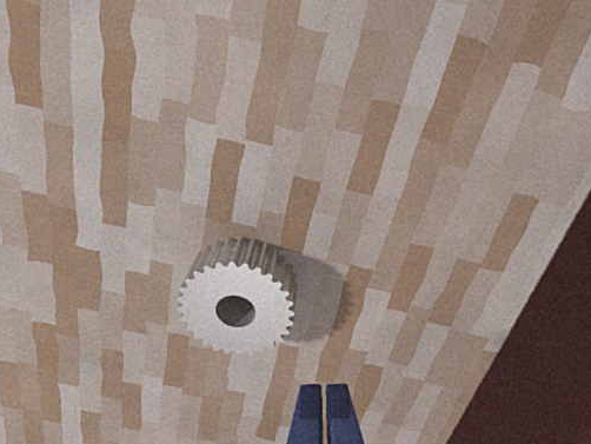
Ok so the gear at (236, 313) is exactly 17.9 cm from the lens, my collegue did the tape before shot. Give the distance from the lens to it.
17.9 cm
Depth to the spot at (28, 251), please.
18.4 cm
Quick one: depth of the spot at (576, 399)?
48.1 cm
